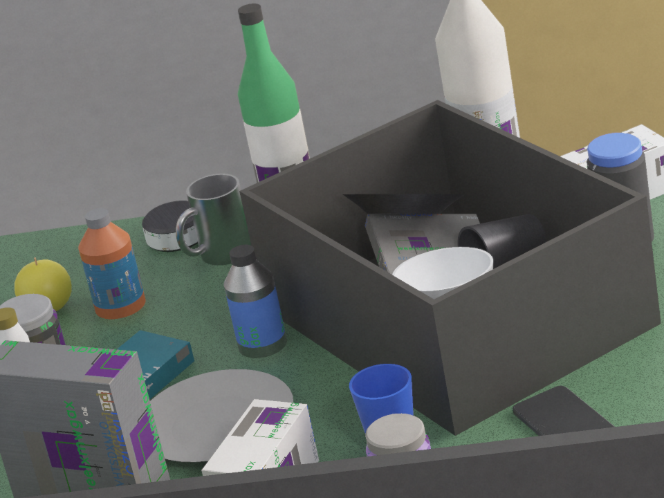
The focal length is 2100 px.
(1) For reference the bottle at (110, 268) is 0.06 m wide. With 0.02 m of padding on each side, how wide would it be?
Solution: 0.1 m.
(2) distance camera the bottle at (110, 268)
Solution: 2.43 m.
